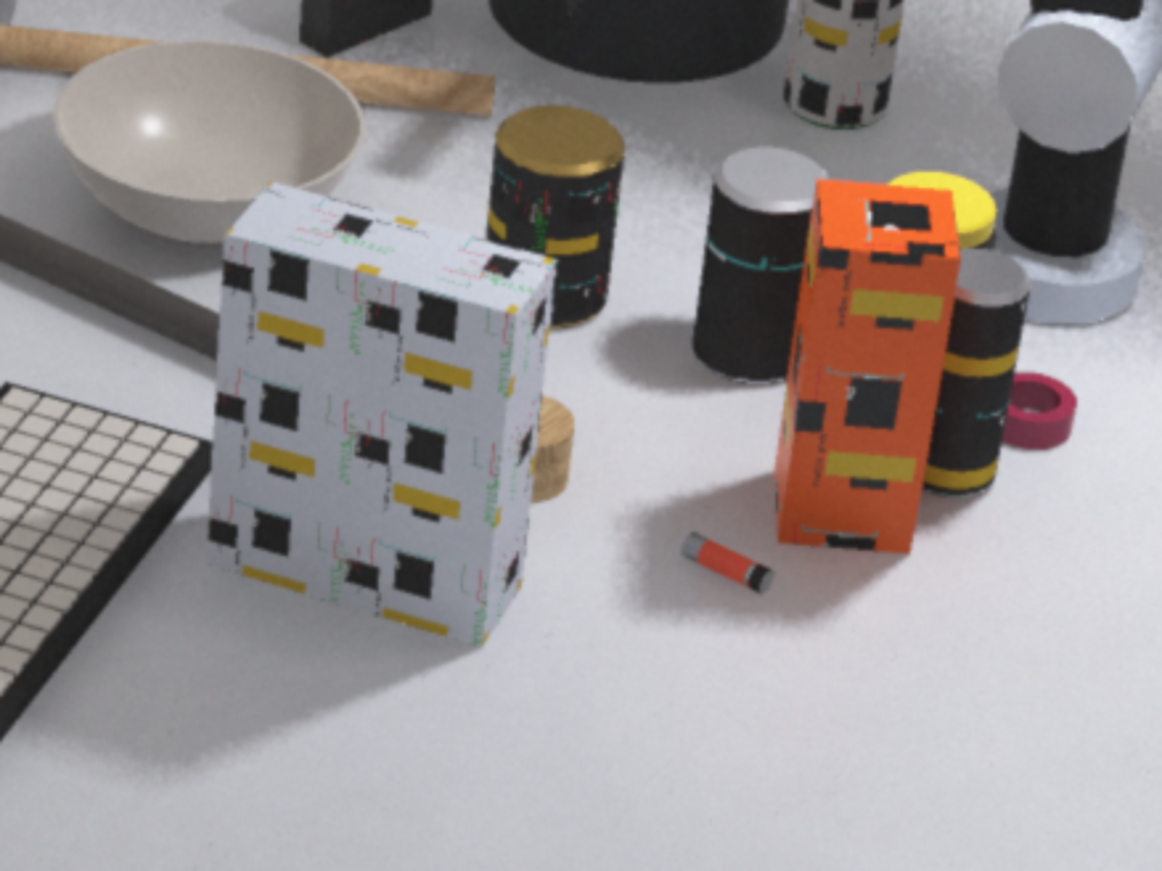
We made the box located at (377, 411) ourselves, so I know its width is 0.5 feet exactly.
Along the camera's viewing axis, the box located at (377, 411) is 6.5 feet out.
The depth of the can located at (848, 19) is 7.9 feet.
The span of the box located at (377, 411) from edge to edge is 0.5 feet.
